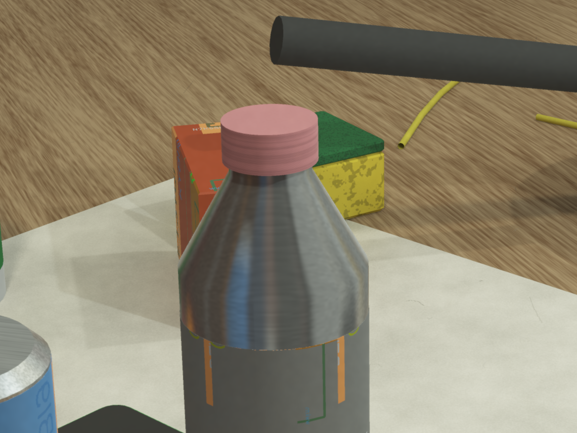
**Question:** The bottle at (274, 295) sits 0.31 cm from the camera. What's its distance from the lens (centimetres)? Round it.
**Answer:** That 0.31 cm doesn't fit this picture. I'd estimate 51 cm.

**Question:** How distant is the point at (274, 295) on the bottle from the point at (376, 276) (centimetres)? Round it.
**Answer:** roughly 29 cm

